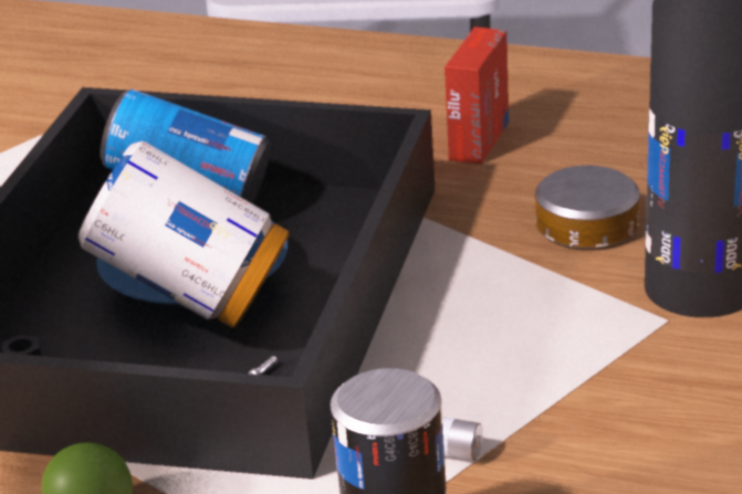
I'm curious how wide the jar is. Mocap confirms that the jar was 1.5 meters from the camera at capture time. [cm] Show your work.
Distance from the camera ≈ 150.0 cm (from the question)
Edges: (152, 288), (212, 182)
Span in pixels = √((212 − 152)² + (288 − 182)²) = 122 px
Focal length ≈ 1800 px
Actual span = distance from the camera × span in pixels ÷ focal length = 150.0 × 122 ÷ 1800 = 10.2 cm
